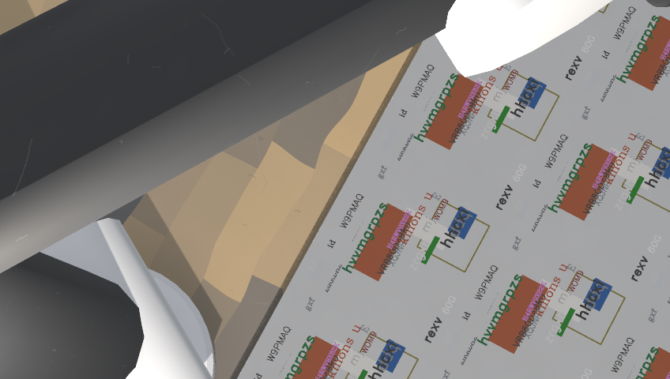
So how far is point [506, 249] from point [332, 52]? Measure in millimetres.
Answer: 1589
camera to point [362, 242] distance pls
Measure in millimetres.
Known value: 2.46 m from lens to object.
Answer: 2460
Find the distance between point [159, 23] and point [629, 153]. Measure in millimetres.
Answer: 1708
